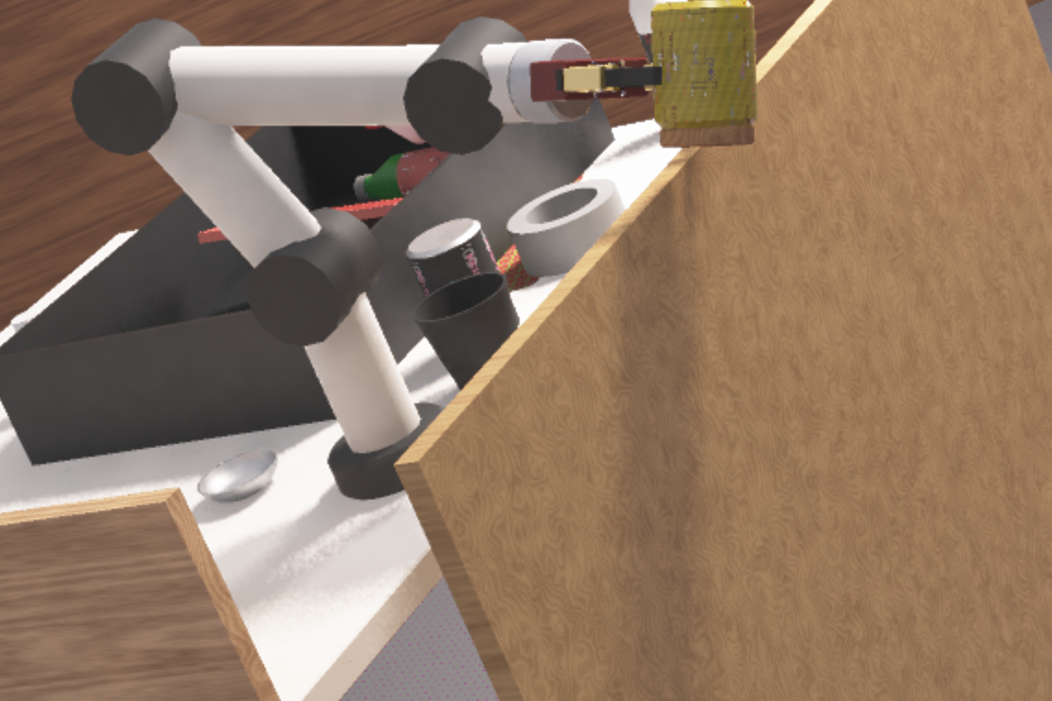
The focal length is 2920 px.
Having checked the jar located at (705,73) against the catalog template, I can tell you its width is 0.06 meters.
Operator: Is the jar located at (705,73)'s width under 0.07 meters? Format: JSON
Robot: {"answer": true}
